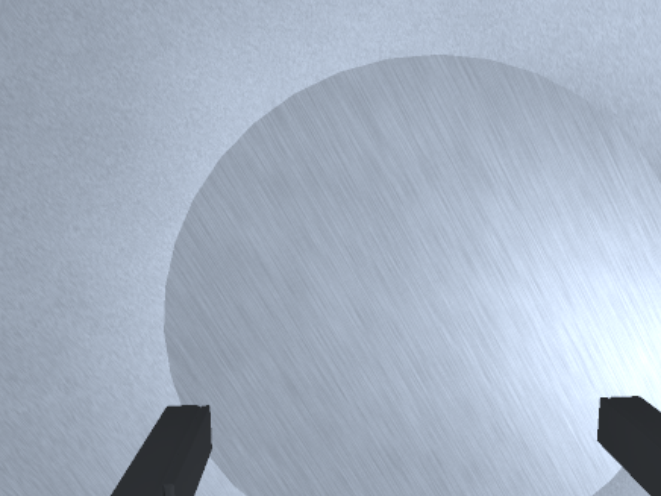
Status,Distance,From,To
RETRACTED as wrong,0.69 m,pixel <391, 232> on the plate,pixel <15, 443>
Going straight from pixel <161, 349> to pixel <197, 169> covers 0.05 m.
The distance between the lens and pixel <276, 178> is 0.13 m.
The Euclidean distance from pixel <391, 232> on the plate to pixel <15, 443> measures 0.11 m.
